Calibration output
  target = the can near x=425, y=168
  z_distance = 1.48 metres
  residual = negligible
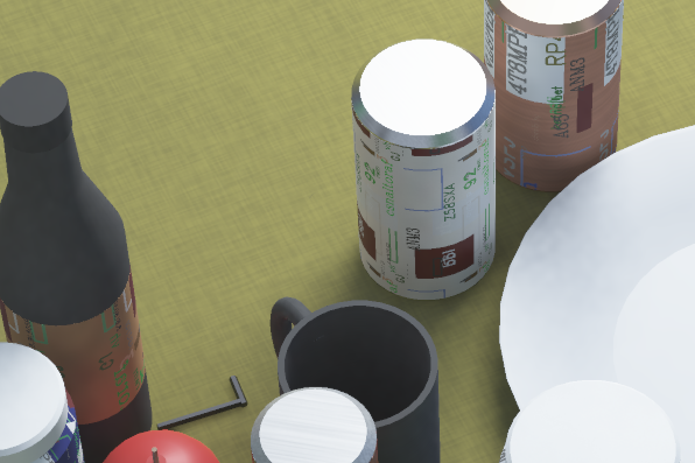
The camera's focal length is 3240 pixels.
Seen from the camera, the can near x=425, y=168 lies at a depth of 1.48 metres.
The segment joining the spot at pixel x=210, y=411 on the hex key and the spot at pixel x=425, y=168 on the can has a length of 0.16 metres.
